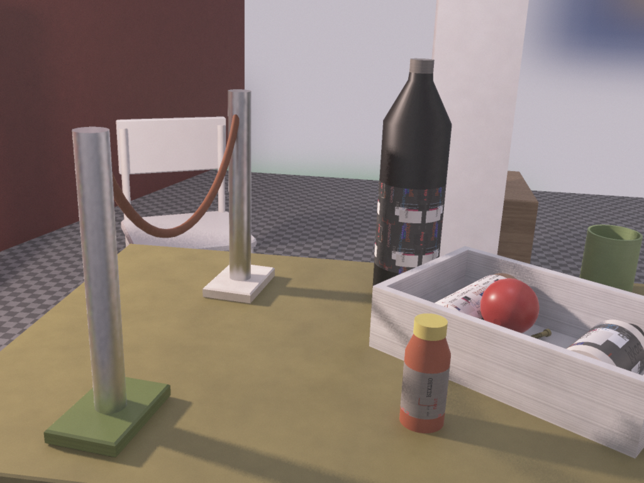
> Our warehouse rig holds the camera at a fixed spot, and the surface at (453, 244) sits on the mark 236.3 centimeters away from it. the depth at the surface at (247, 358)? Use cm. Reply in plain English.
The depth is 79.4 cm.
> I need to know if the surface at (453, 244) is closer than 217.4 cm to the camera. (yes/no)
no
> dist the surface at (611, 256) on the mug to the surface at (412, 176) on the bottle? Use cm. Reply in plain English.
I get 30.8 cm.
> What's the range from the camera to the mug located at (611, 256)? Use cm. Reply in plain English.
The depth is 96.4 cm.
